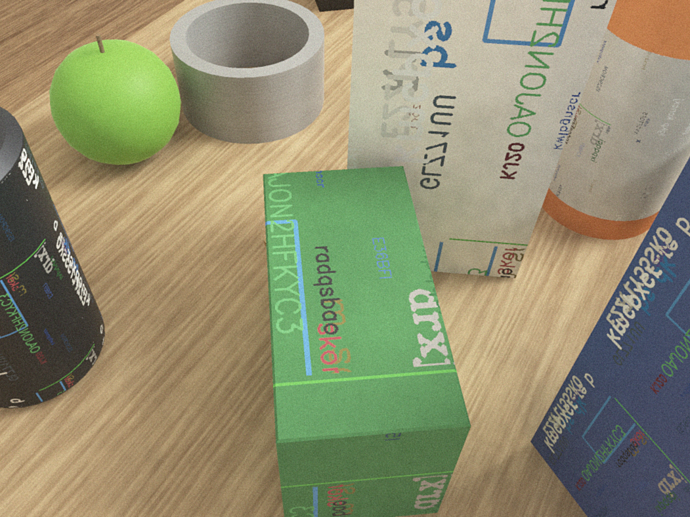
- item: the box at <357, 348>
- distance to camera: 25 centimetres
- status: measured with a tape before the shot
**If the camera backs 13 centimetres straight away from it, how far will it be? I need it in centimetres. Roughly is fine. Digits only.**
38

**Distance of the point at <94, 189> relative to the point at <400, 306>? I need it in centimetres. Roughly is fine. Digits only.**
26

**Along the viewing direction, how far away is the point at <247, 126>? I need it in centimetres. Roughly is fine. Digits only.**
45

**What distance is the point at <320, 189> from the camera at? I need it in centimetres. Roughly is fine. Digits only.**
31

